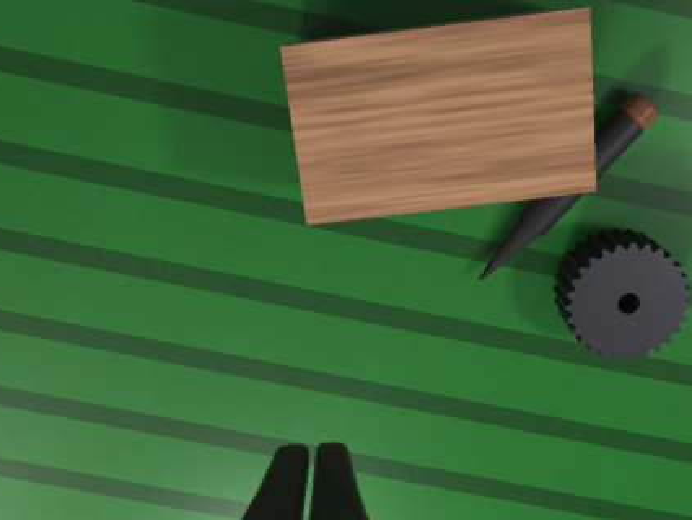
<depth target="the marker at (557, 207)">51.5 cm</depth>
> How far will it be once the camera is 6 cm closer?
45.5 cm.
